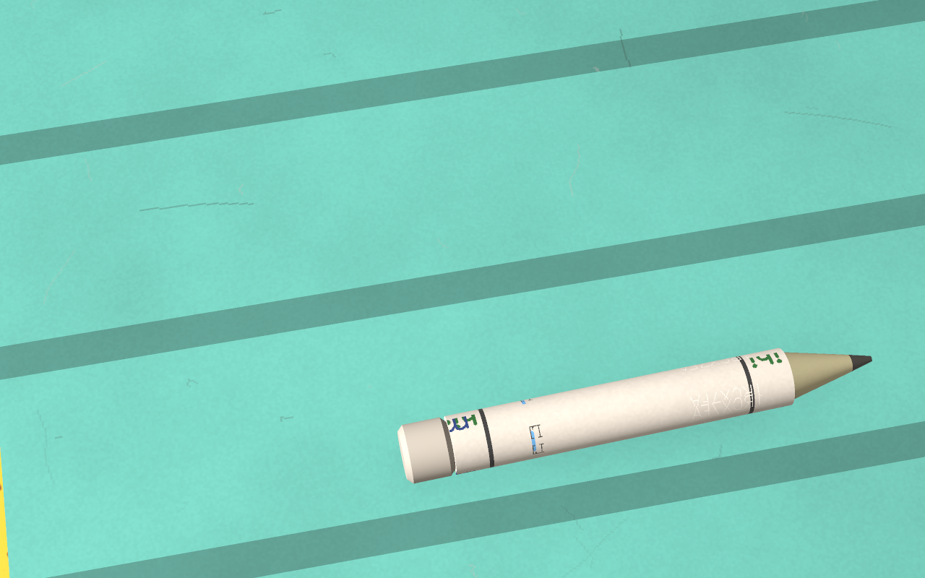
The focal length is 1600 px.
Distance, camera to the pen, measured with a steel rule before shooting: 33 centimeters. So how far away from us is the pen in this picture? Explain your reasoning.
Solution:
Distance = 33.0 cm (as stated)
Answer: 33.0 cm
